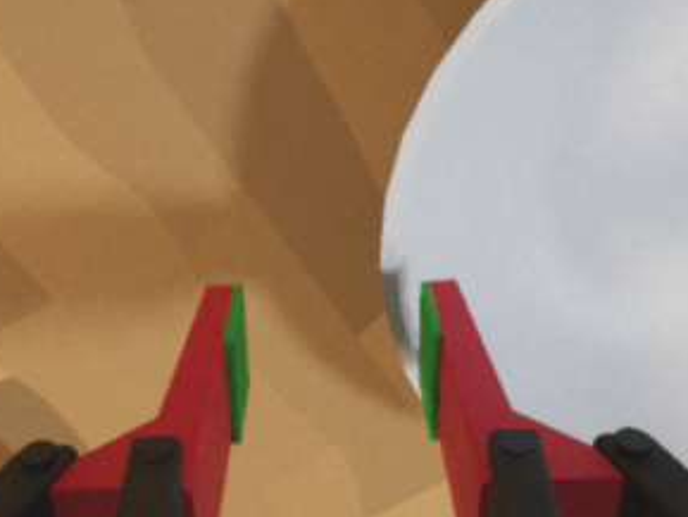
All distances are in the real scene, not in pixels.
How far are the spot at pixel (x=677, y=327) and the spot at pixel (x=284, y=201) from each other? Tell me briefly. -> Close to 10.5 cm.
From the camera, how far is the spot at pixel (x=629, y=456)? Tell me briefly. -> Somewhere near 10.5 cm.
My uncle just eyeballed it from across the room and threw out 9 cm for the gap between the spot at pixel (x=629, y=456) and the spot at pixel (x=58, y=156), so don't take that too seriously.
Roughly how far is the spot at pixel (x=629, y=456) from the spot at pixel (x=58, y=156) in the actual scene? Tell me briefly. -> Estimated: 14 cm.
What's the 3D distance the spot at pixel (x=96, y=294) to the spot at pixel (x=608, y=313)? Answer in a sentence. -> My estimate is 13 cm.
